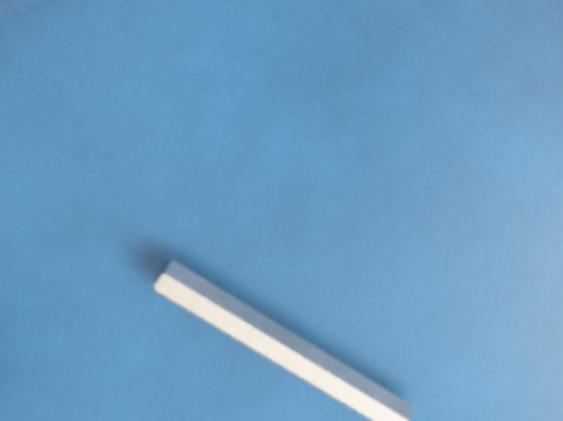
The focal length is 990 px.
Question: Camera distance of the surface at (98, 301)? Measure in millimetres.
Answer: 231 millimeters

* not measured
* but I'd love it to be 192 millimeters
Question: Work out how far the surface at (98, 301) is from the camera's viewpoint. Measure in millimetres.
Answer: 231 millimeters

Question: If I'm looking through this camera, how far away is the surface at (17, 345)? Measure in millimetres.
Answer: 235 millimeters

